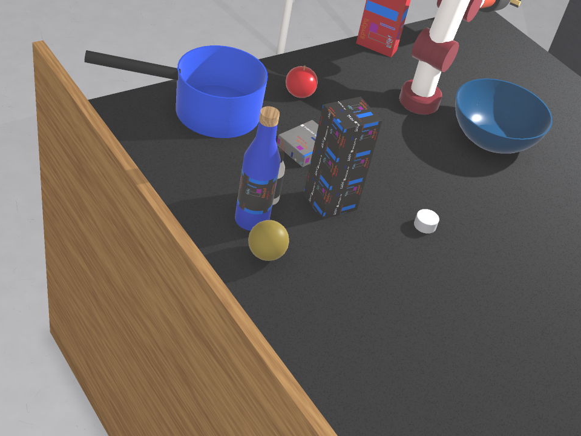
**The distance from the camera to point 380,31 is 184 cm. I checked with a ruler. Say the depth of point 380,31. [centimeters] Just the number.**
184

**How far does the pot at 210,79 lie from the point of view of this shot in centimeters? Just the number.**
168

